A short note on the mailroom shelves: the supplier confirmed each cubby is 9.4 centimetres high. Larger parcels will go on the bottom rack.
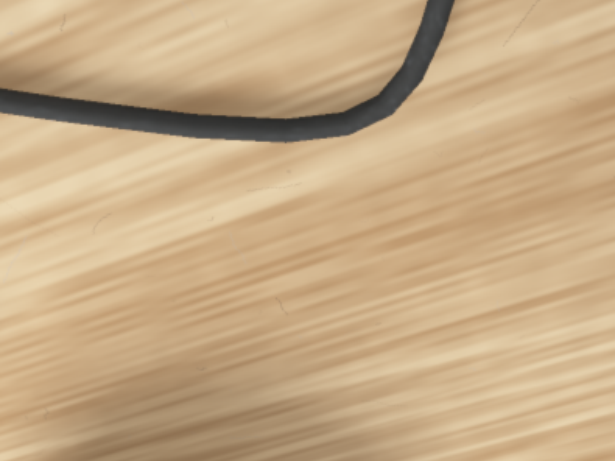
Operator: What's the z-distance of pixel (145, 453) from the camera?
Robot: It's 25.1 centimetres away.
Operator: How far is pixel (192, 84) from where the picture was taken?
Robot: Somewhere near 17.9 centimetres.
